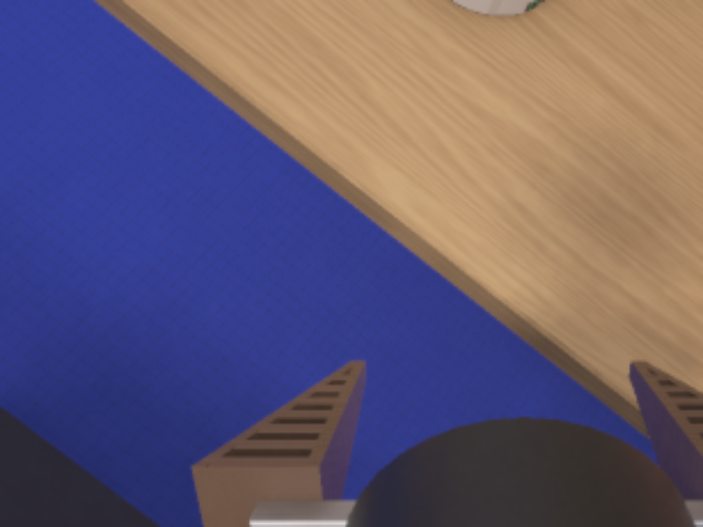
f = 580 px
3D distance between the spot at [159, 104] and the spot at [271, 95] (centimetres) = 79.1
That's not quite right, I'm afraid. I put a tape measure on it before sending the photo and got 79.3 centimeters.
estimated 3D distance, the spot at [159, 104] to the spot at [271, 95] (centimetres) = 79.3
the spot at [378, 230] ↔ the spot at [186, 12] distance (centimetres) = 70.8
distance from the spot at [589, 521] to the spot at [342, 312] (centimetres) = 87.4
